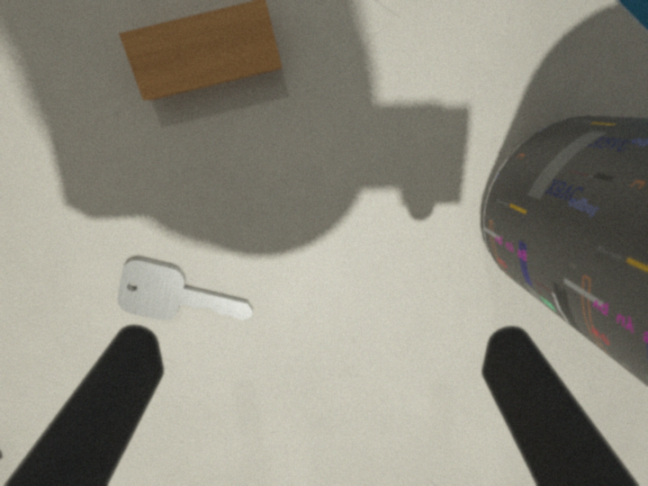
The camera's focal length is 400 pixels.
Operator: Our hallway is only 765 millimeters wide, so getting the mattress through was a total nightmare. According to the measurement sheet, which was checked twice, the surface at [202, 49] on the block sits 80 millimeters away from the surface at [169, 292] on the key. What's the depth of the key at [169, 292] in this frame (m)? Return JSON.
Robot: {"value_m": 0.143}
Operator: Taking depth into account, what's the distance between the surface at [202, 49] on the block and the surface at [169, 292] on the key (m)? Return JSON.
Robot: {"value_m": 0.08}
